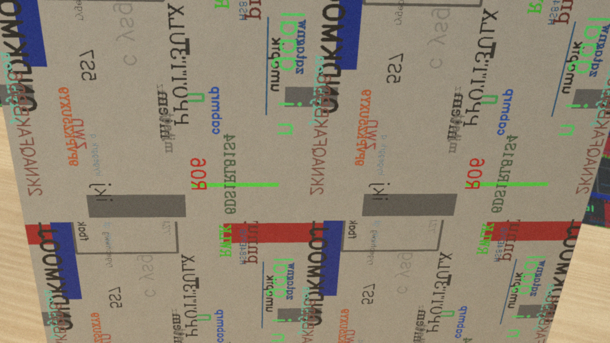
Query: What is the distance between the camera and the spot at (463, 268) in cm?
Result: approx. 24.8 centimeters
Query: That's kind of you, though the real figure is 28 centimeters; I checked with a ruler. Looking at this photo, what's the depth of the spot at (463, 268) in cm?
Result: 28 centimeters
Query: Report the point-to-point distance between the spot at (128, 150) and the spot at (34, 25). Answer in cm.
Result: approx. 4.7 centimeters
